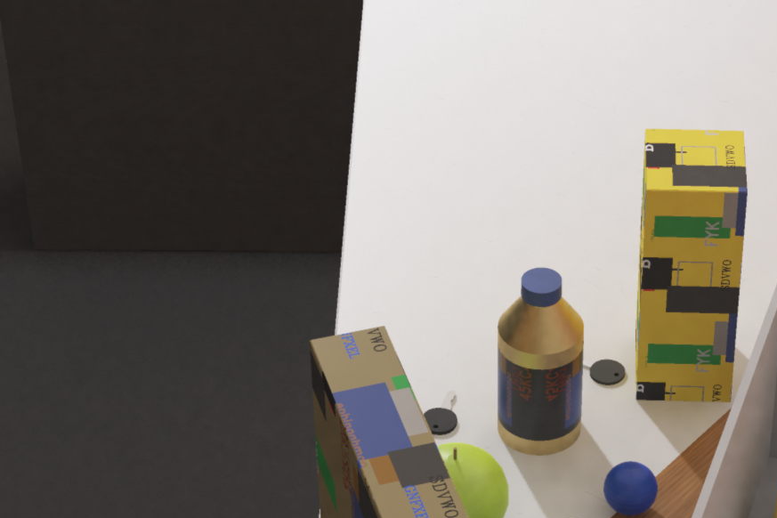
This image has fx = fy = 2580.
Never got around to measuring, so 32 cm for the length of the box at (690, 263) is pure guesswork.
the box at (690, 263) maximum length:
22 cm
